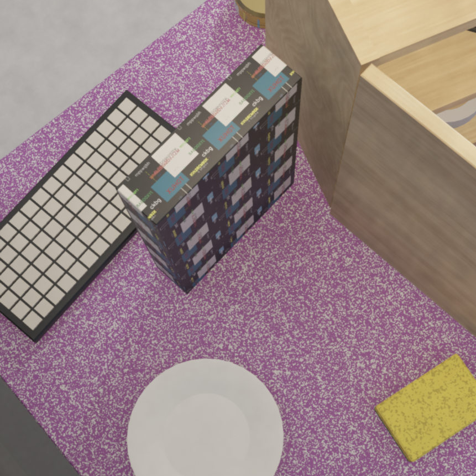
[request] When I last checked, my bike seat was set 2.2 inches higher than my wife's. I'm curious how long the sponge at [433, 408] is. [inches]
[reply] Estimated 4.5 inches.
